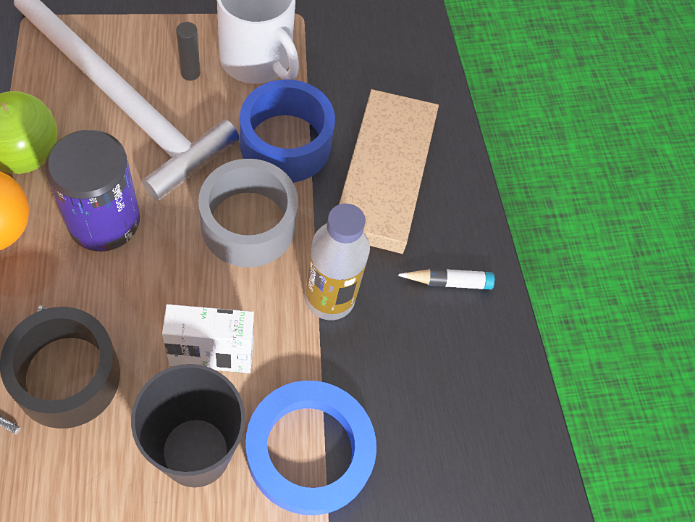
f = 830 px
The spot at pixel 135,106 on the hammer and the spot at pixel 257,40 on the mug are 14 centimeters apart.
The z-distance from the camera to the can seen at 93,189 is 73 centimeters.
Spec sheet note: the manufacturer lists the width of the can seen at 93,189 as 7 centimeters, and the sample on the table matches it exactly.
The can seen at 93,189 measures 7 centimeters across.
